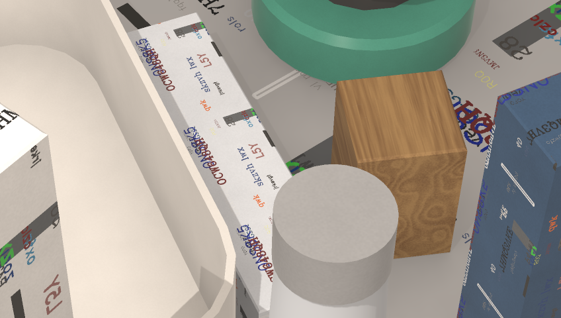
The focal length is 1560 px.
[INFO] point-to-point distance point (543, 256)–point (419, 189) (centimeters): 12.5
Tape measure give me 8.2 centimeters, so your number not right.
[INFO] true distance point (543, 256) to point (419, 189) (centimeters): 8.2
